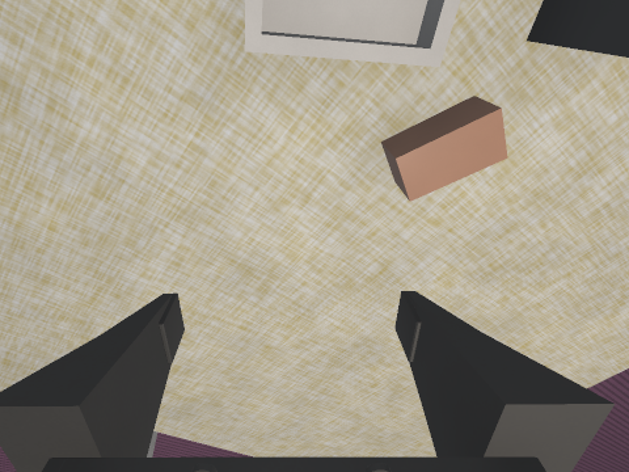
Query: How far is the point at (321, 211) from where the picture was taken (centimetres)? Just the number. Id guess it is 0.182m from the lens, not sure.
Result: 25.2
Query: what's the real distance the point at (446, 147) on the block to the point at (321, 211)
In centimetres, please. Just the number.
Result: 9.1
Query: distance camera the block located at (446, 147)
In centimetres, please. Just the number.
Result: 20.6
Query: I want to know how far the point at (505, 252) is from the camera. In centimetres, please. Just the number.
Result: 30.4
